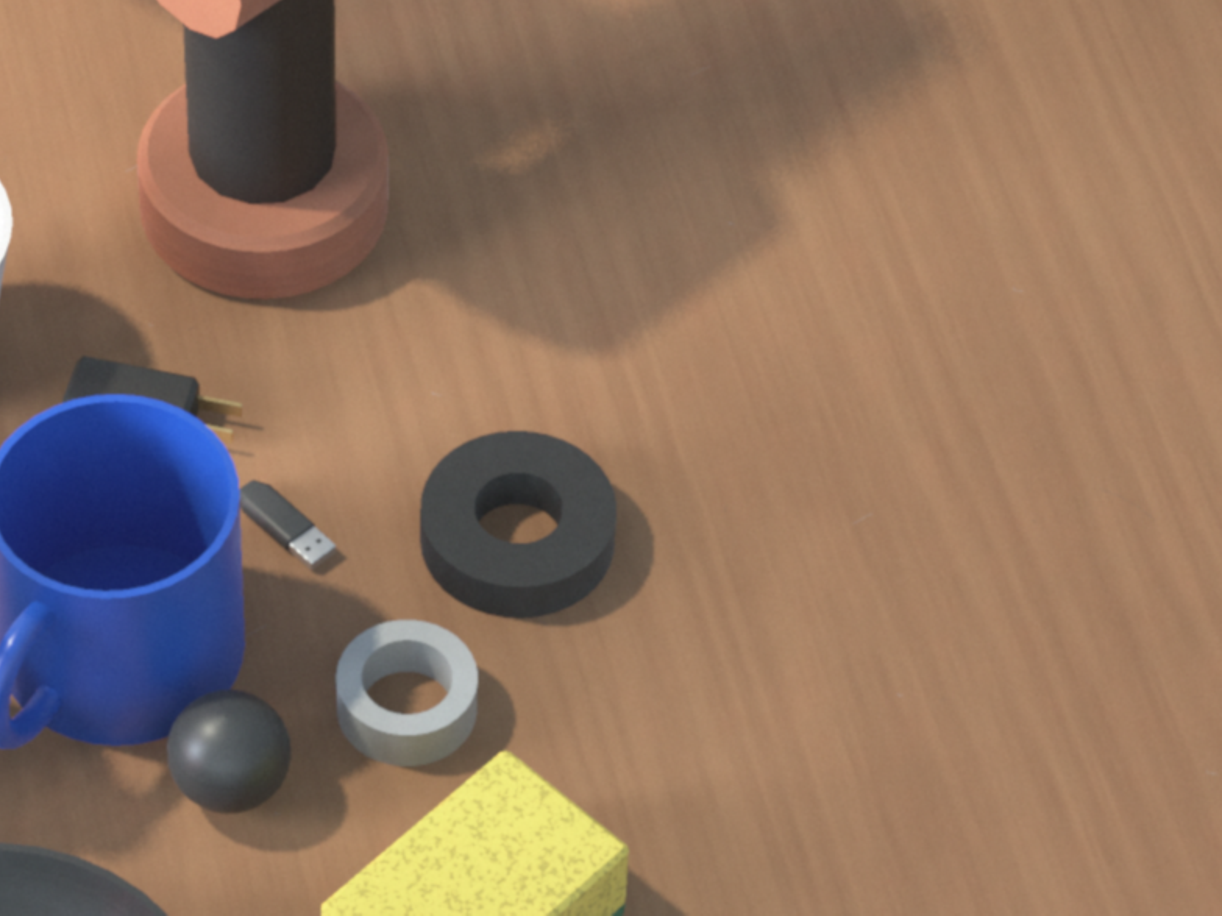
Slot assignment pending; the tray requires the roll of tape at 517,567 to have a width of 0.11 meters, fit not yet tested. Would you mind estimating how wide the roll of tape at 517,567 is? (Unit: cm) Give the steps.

Distance ≈ 180.6 cm
Opposite edges: (420, 524), (615, 524)
Size in pixels = 615 - 420 = 195 px
Focal length ≈ 5050 px
Actual size = distance · size in pixels / focal length = 180.6 · 195 / 5050 = 7.0 cm
